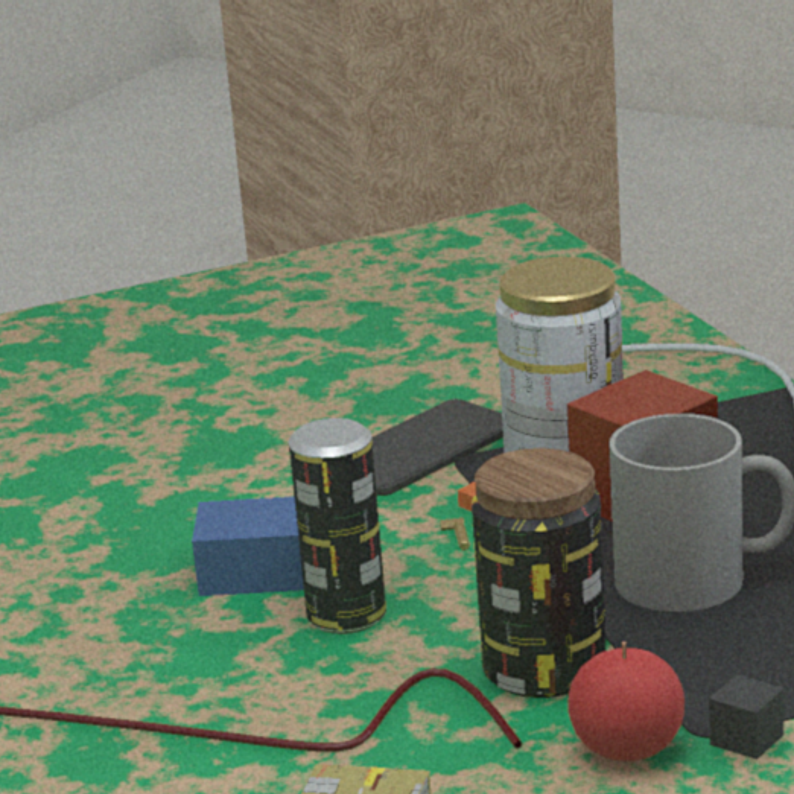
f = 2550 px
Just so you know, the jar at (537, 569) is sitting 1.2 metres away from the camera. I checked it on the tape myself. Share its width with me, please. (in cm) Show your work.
Distance = 120.0 cm, as given
Edges: (476, 576), (602, 570)
Size in the image = √((602 - 476)² + (576 - 570)²) = 126 px
Physical size = distance × size in the image / focal length = 120.0 × 126 / 2550 = 5.9 cm
